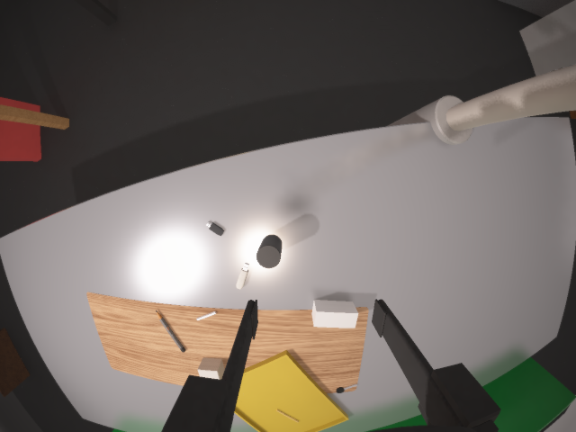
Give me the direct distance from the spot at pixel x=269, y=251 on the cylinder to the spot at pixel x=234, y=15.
47.9 inches
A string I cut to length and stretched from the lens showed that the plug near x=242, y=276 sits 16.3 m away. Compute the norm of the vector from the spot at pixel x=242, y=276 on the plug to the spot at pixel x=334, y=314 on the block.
6.4 inches
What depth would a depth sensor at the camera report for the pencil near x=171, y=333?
17.2 inches
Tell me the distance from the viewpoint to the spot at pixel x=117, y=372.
18.6 inches
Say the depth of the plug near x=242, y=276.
That 16.3 m doesn't fit this picture. I'd estimate 16.3 inches.
